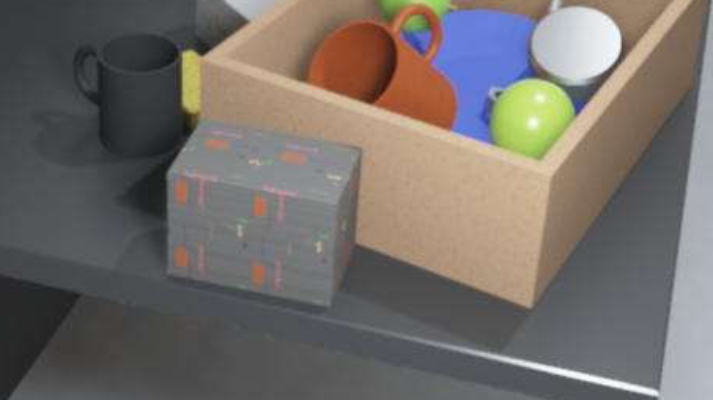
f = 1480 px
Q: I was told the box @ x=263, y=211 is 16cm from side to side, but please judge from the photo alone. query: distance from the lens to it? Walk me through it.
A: Physical size ~ 14.4 cm
Opposite edges: (168, 194), (355, 229)
Size in pixels = sqrt((355 - 168)**2 + (229 - 194)**2) = 190 px
Distance = focal length * physical size / size in pixels = 1480 * 14.4 / 190 = 112.2 cm
